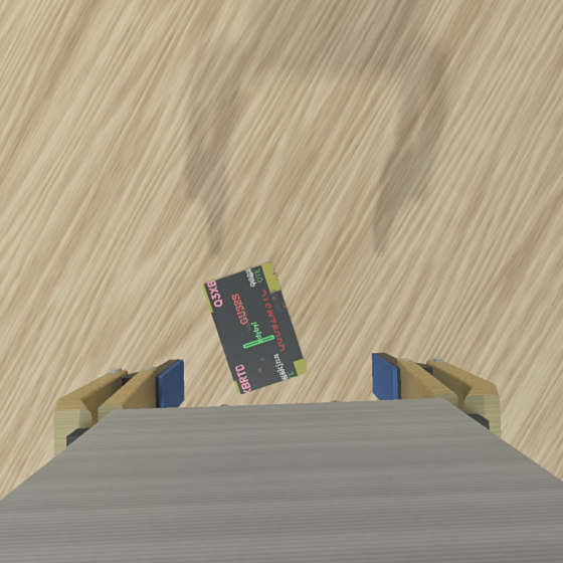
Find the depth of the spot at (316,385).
About 8.7in from the camera.

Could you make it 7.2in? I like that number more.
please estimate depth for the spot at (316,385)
Depth: 8.7in.

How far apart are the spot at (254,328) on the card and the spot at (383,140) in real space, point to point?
~6.5in

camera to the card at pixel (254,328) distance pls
Depth: 8.6in.

